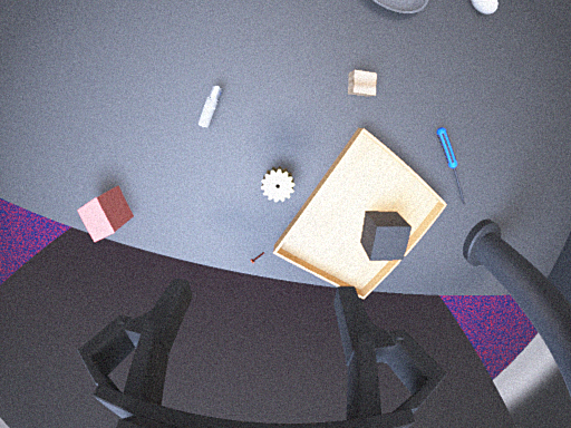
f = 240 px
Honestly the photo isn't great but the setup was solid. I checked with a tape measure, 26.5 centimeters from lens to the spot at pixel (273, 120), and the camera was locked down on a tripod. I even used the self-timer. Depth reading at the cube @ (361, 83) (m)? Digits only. 0.222
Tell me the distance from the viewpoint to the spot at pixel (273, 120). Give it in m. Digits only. 0.265
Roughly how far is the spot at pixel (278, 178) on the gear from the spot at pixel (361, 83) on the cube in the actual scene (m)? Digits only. 0.146
